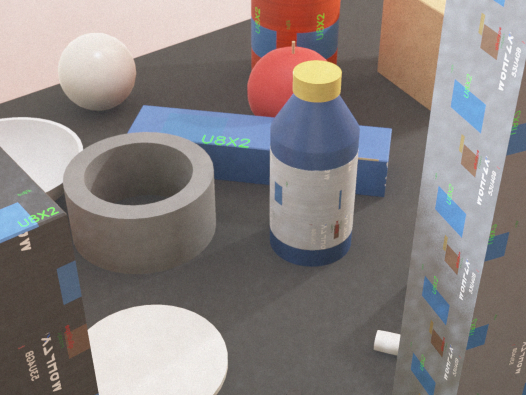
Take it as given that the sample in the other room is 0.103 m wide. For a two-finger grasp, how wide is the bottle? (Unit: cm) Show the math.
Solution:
Depth ≈ 55.0 cm
Edges: (270, 163), (356, 163)
Span in pixels = 356 − 270 = 86 px
Focal length ≈ 850 px
Real span = depth × span in pixels / focal length = 55.0 × 86 / 850 = 5.6 cm
